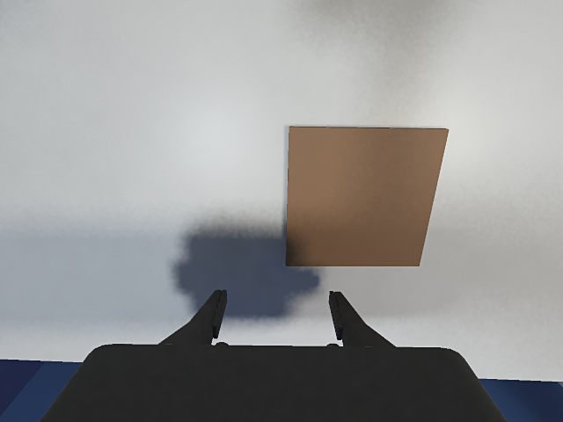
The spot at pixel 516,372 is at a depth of 19.2cm.
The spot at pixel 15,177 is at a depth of 13.7cm.
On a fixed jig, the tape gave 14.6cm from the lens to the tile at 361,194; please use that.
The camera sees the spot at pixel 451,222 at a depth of 15.6cm.
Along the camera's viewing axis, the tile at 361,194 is 14.6cm out.
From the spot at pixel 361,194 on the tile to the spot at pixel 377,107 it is 4cm.
